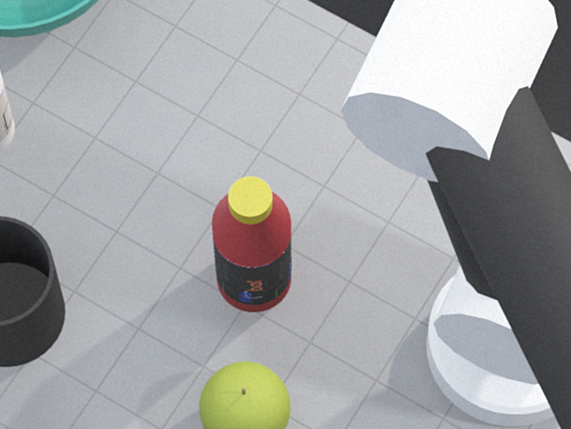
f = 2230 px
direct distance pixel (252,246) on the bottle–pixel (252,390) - 0.1 metres.
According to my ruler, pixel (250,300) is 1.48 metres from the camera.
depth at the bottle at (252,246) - 1.41 metres.
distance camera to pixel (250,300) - 1.48 metres.
